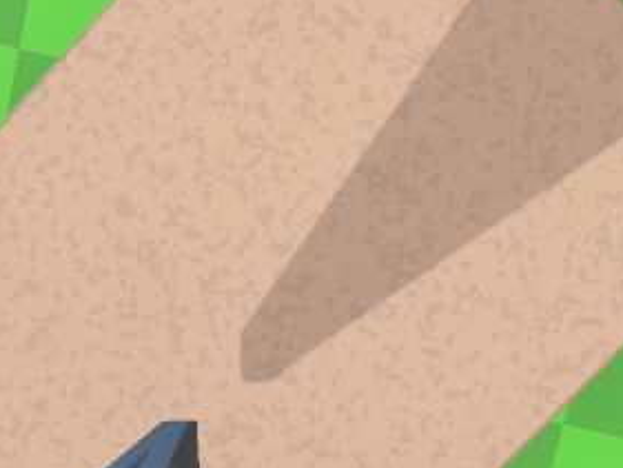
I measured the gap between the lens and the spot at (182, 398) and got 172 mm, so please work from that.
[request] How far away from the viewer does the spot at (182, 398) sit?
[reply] 172 mm
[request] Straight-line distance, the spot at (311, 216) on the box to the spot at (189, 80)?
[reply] around 25 mm
